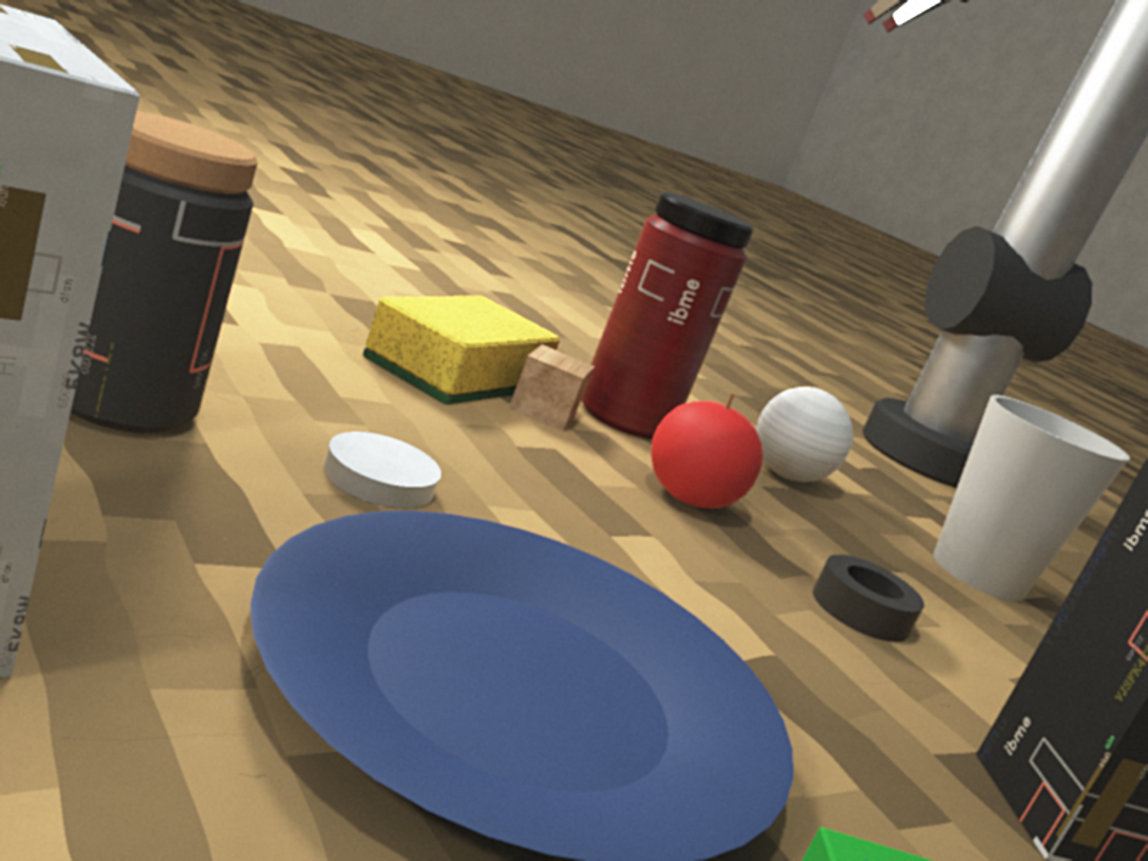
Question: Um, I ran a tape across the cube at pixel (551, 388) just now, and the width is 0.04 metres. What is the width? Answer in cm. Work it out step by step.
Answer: Real size = 4.0 cm (your figure)
There's nothing to calculate: the width is 4.0 cm.
